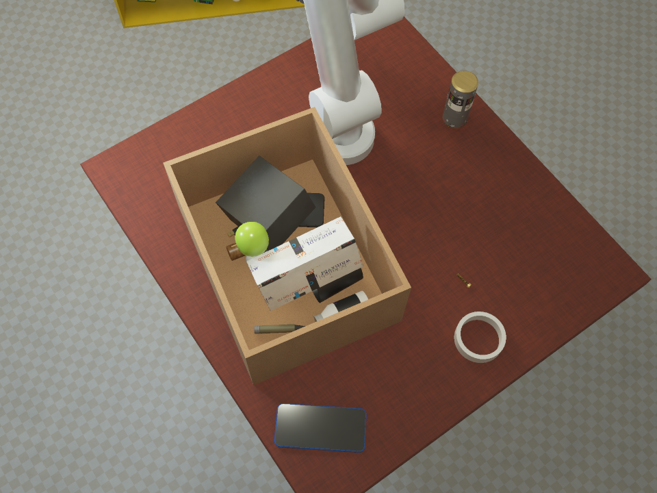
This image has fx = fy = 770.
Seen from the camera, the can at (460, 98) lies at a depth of 1.54 m.
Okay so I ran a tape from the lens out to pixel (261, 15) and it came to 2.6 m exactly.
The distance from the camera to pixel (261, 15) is 2.6 m.
